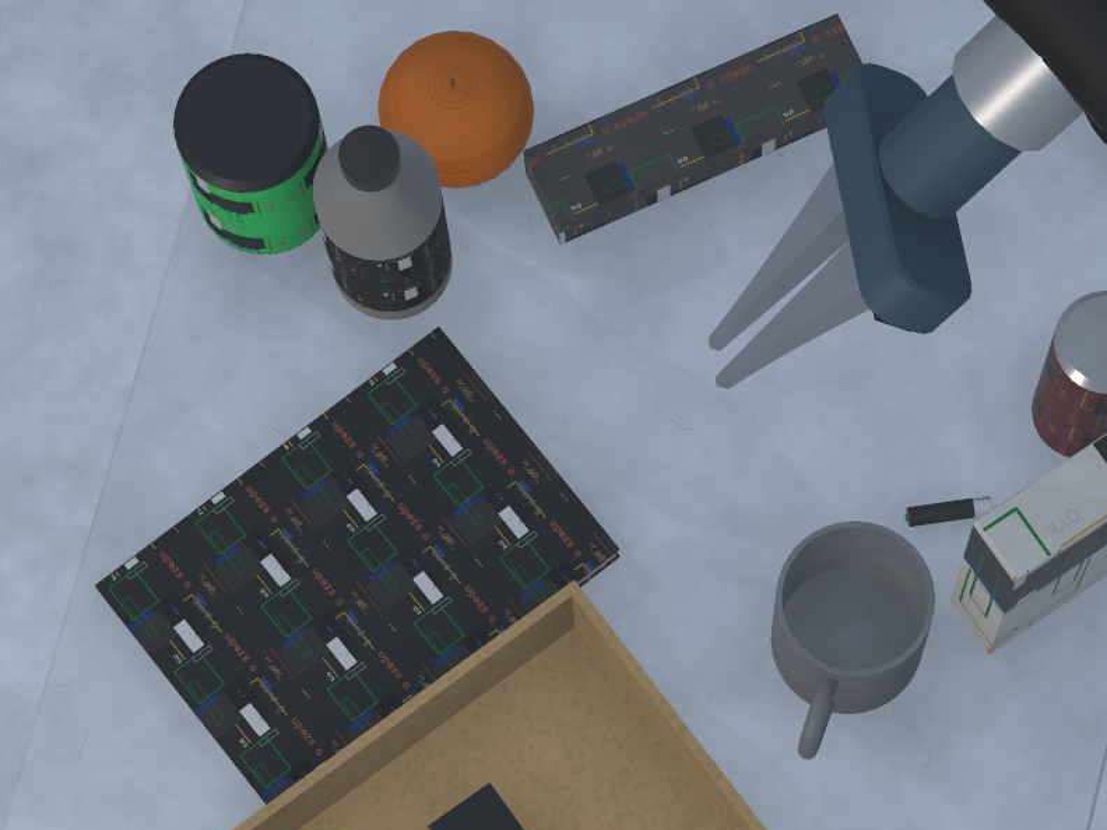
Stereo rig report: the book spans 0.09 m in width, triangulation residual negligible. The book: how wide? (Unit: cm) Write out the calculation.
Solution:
Real span ~ 9.0 cm (given)
There's nothing to calculate: the width is 9.0 cm.
